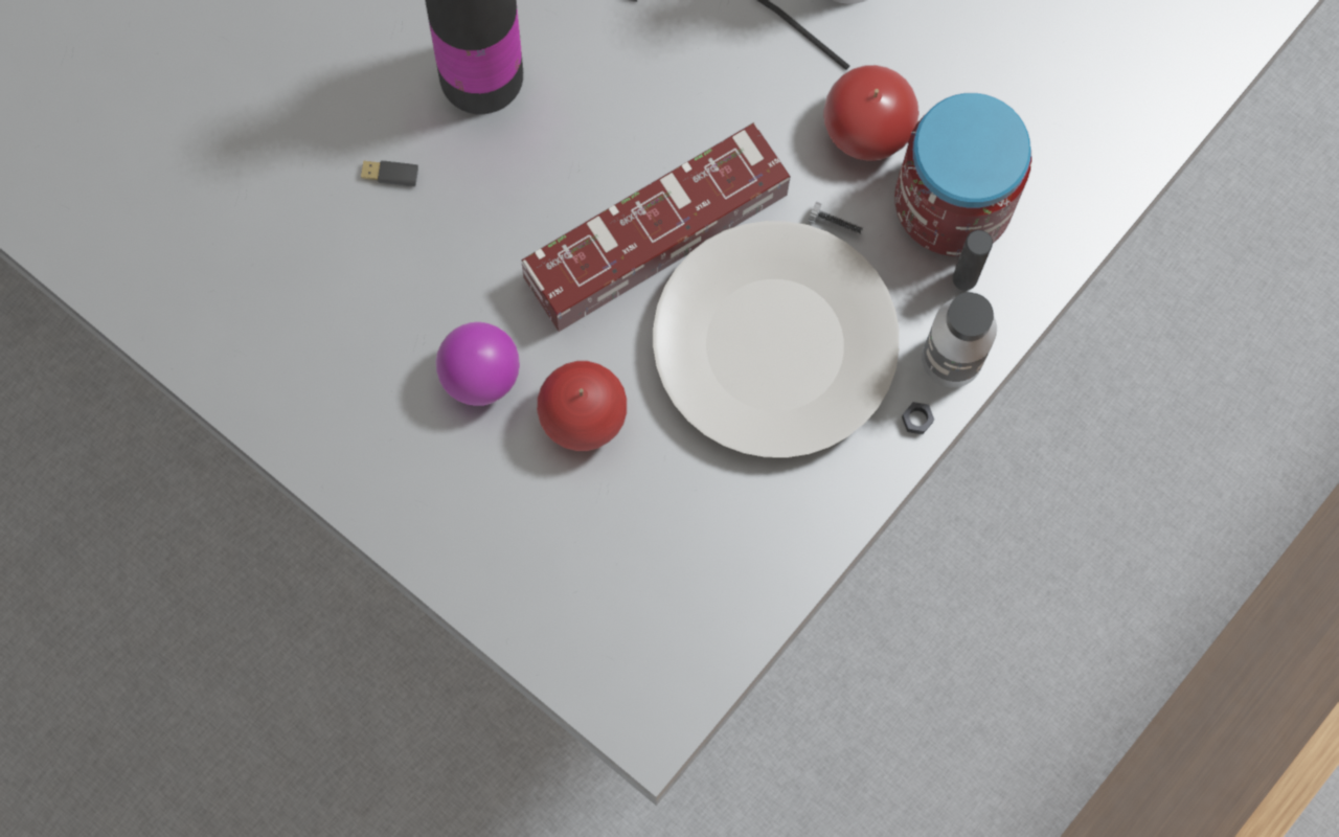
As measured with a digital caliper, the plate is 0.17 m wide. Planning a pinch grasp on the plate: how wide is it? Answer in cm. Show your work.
Actual span: about 17.0 cm (from the question)
Answer: 17.0 cm
